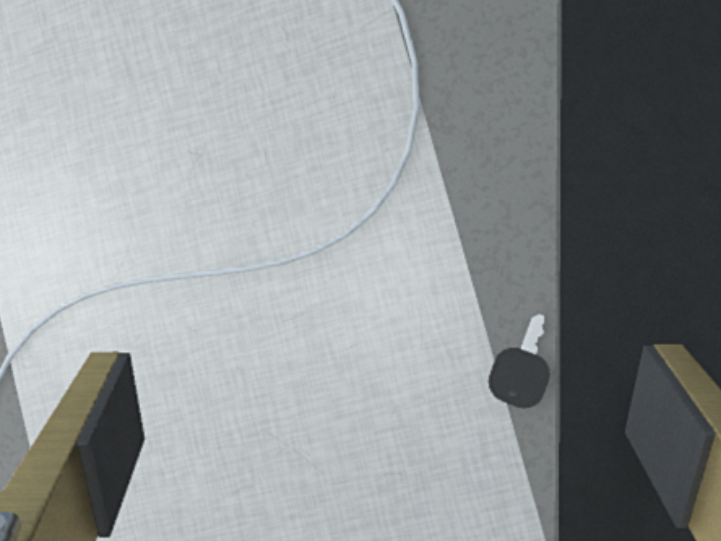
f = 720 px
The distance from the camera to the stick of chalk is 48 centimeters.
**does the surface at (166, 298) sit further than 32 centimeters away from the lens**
yep

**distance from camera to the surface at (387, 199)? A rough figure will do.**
37 centimeters

